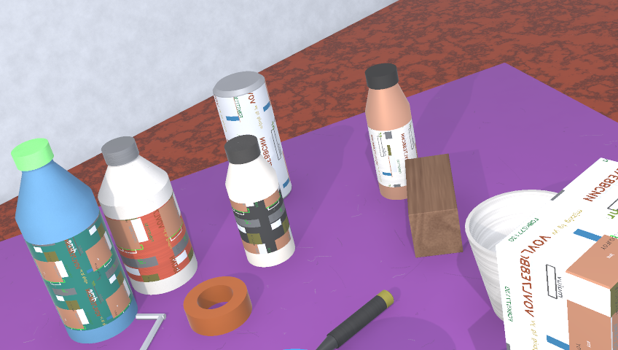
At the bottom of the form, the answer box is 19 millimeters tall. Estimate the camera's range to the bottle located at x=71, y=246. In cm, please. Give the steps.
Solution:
Real size ≈ 18.5 cm
Endpoints: (24, 141), (113, 336)
Apparent size = sqrt((113 - 24)^2 + (336 - 141)^2) = 214 px
Focal length ≈ 810 px
Depth = focal length * real size / apparent size = 810 * 18.5 / 214 = 70.0 cm
